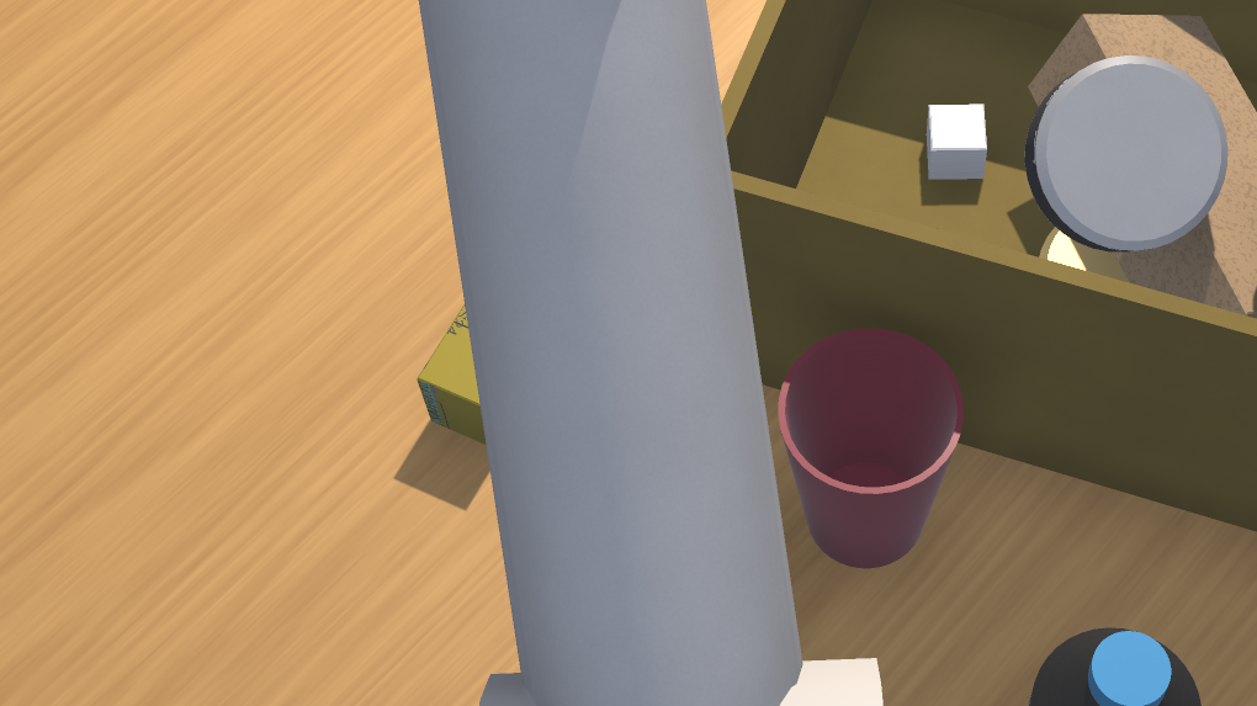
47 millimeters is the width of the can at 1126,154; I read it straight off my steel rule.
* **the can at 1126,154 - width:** 47 millimeters
